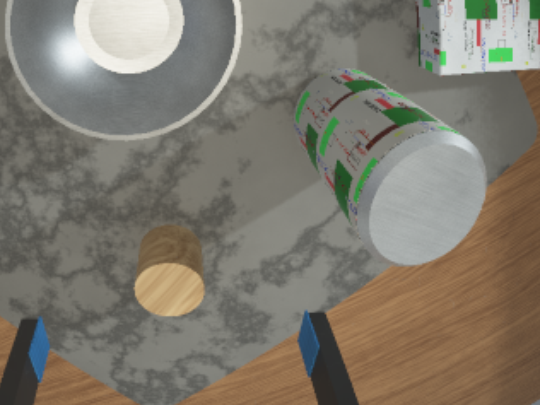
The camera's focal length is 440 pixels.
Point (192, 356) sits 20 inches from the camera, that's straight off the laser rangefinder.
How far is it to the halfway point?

10 inches

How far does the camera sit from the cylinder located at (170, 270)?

about 14.3 inches

